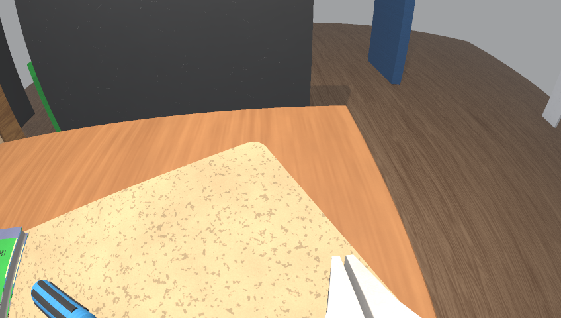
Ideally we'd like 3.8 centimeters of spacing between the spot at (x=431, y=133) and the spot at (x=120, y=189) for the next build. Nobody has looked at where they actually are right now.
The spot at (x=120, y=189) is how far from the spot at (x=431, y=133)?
171.6 centimeters

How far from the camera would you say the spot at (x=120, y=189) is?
18.2 centimeters

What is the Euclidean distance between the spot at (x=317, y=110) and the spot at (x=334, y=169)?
9.1 centimeters

